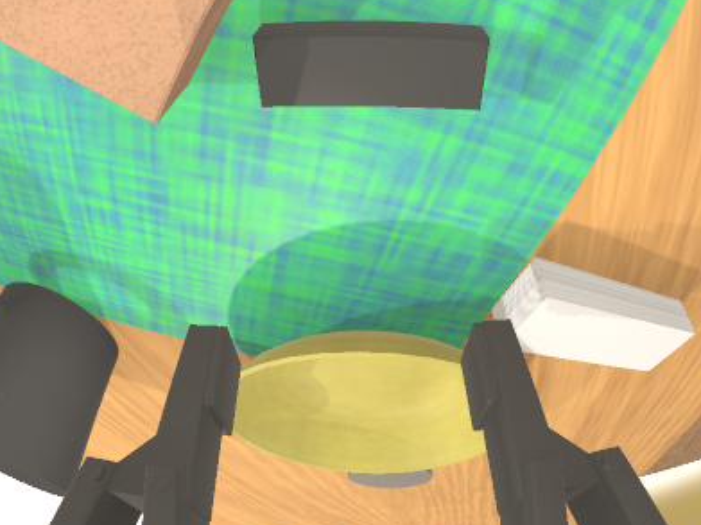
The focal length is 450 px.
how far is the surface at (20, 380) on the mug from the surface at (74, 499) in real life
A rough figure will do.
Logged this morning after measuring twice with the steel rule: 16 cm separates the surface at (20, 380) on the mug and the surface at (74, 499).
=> 16 cm
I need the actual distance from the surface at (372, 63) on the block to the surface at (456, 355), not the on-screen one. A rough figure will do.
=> 13 cm
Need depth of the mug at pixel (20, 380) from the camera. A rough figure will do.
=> 20 cm
